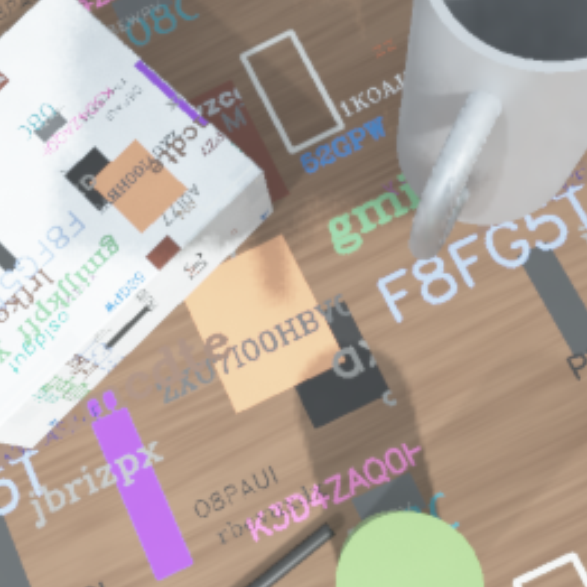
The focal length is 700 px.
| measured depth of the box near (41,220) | 25.6 cm |
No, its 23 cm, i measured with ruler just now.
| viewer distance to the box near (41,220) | 23 cm |
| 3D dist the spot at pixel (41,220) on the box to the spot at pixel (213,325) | 6.6 cm |
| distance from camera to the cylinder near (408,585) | 16.5 cm |
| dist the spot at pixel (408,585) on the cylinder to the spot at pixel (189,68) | 20.5 cm |
